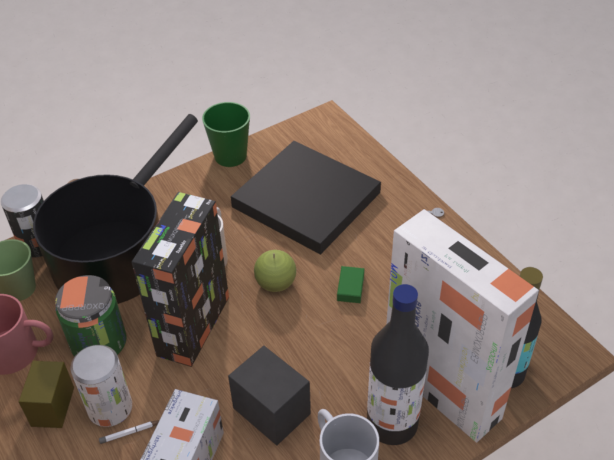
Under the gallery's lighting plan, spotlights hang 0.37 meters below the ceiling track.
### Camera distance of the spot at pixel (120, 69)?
The spot at pixel (120, 69) has a depth from the camera of 3.36 meters.

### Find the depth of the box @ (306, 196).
The range from the camera to the box @ (306, 196) is 1.53 meters.

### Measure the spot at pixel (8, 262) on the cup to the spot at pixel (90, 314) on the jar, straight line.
The straight-line distance between the spot at pixel (8, 262) on the cup and the spot at pixel (90, 314) on the jar is 0.27 meters.

